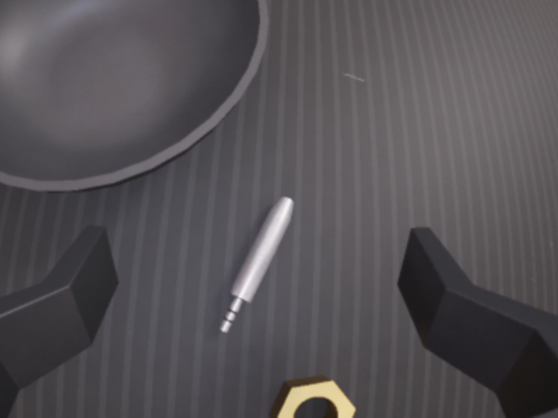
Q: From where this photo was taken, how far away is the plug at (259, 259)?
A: 138 mm from the camera.
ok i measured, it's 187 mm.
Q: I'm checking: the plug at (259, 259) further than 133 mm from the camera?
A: yes
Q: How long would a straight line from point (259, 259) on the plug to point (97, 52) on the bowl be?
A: I get 158 mm.
